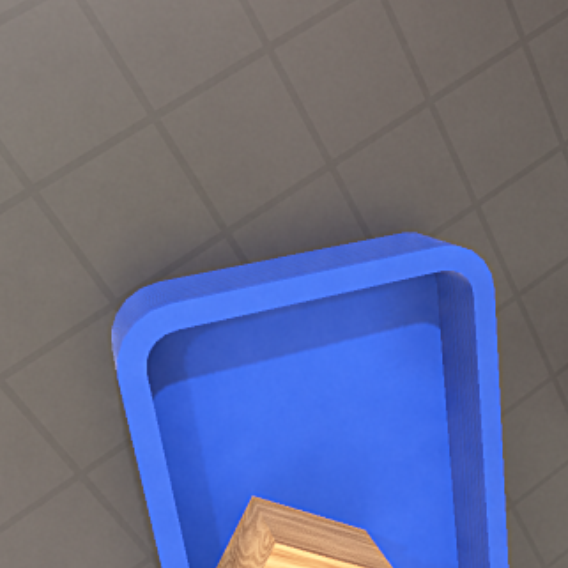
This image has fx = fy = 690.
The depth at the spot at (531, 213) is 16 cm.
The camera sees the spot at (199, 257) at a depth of 14 cm.
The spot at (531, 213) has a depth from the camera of 16 cm.
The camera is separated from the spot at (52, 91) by 12.6 cm.
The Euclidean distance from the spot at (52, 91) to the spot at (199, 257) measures 4 cm.
